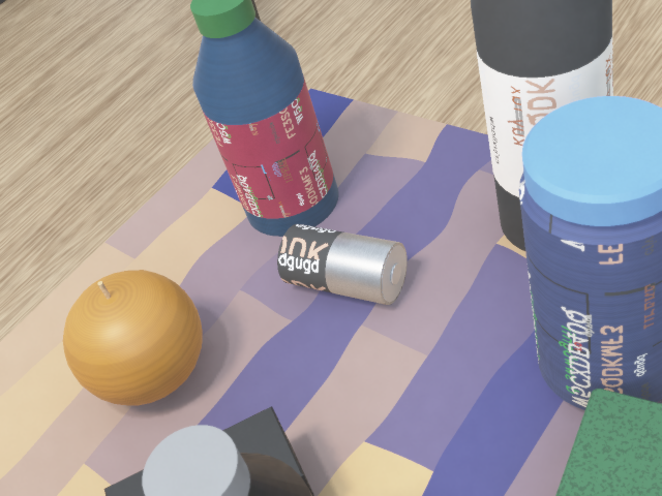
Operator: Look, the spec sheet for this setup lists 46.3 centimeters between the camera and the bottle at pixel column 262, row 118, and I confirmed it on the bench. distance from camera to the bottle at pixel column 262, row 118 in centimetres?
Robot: 46.3 centimeters.
